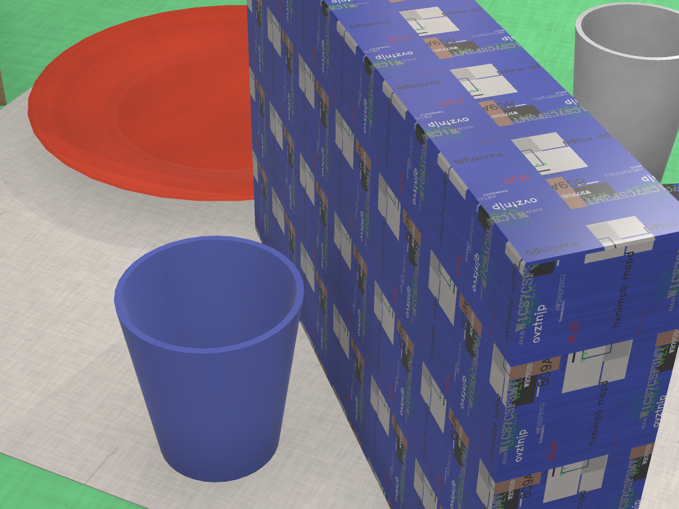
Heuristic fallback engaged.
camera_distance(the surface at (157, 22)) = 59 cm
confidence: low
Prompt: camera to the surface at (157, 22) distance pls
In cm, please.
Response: 84.8 cm

